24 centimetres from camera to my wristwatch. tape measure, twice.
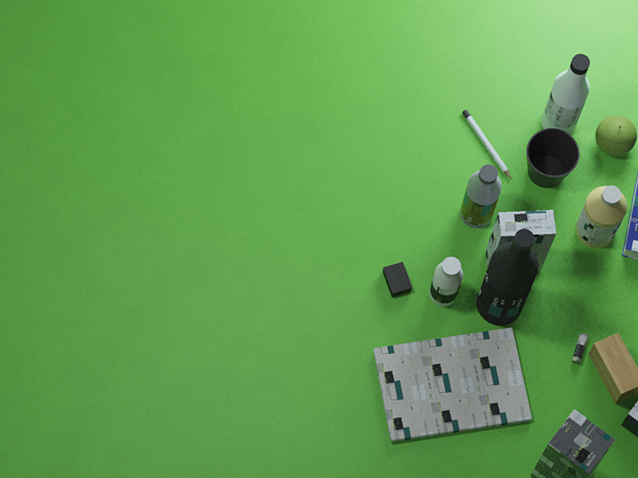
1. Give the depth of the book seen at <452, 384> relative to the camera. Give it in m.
About 3.29 m
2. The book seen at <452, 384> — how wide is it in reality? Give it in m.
About 0.16 m
